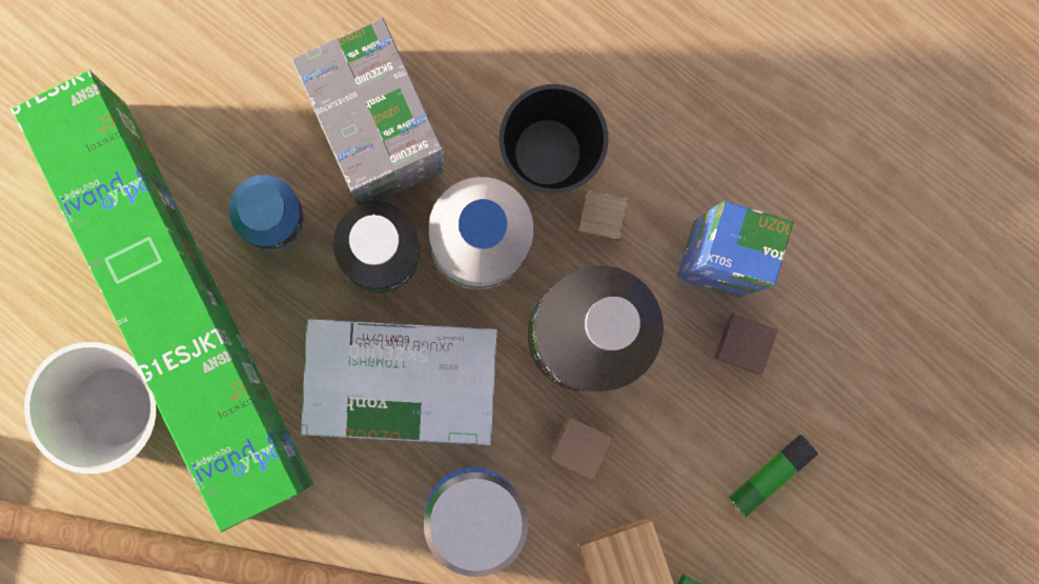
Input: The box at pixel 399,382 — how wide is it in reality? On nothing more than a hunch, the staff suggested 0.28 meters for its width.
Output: 0.07 meters
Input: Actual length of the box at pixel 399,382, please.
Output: 0.12 meters
